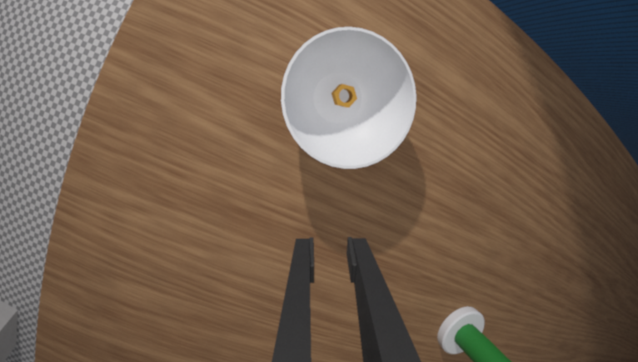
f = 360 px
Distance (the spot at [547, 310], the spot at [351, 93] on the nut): 63.4 cm
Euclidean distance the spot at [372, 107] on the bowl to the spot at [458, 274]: 30.6 cm
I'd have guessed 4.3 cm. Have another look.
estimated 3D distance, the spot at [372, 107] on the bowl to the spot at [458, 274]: 30.6 cm
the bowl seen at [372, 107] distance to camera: 43.4 cm
